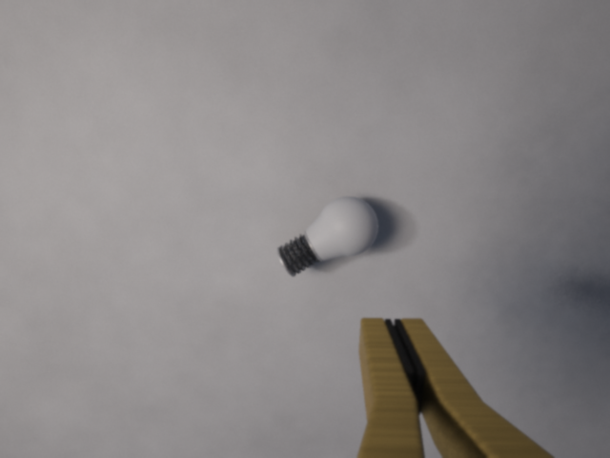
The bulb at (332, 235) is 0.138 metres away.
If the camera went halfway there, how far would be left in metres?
0.069 metres
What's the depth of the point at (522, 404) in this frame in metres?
0.188 metres
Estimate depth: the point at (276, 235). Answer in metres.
0.161 metres
